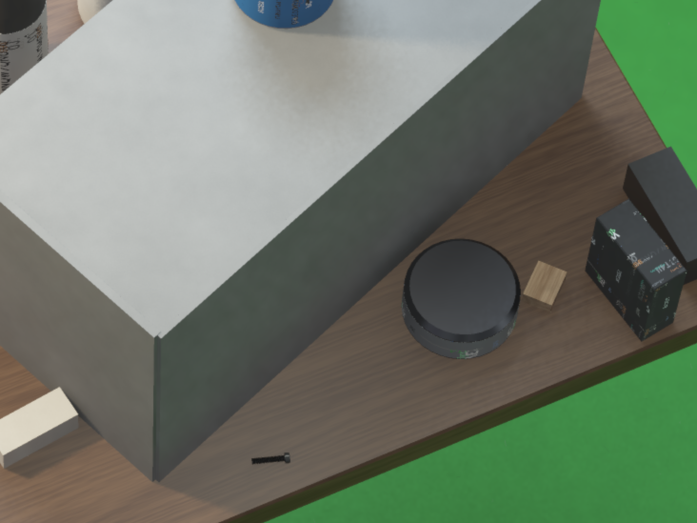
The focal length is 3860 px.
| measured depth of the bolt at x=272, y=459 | 2.75 m |
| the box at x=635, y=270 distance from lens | 2.76 m |
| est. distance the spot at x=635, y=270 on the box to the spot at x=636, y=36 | 1.24 m |
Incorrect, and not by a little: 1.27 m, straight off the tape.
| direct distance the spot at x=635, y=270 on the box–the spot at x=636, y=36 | 1.27 m |
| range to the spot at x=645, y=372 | 3.86 m |
